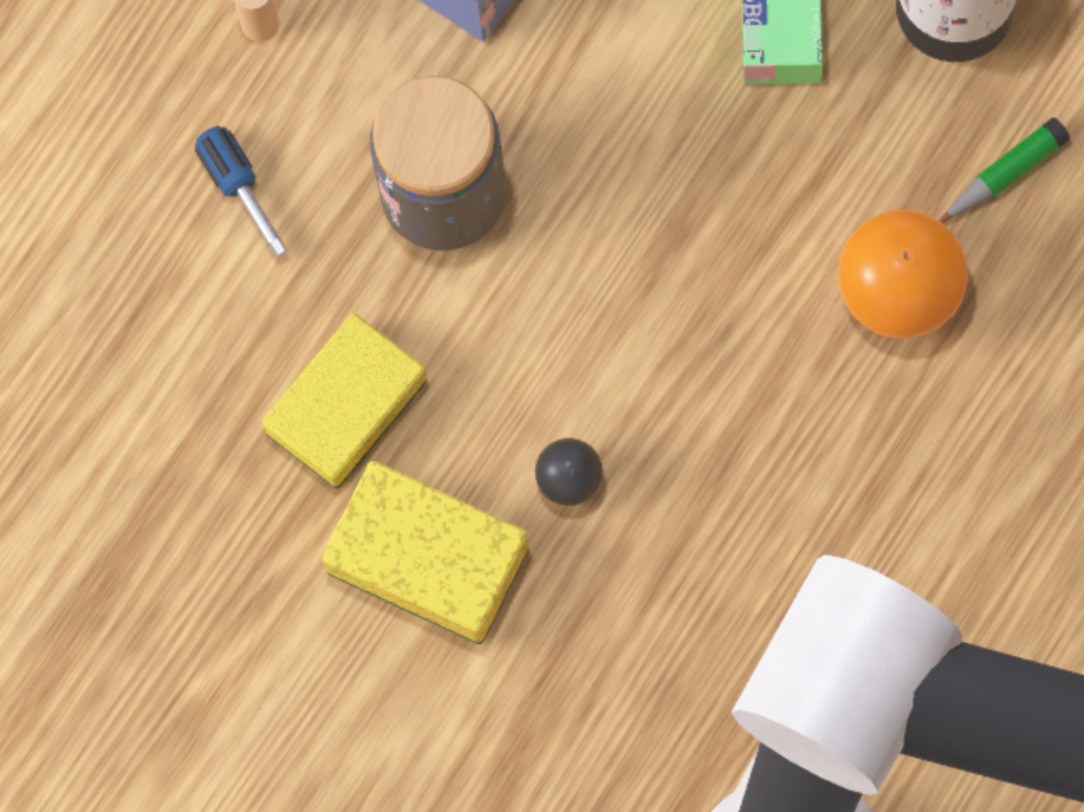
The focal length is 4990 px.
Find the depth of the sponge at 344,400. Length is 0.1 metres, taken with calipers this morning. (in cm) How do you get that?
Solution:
Physical span = 10.0 cm (given)
Endpoints: (297, 458), (393, 342)
Span in pixels = √((393 - 297)² + (458 - 342)²) = 151 px
Distance = focal length × physical span / span in pixels = 4990 × 10.0 / 151 = 330.5 cm
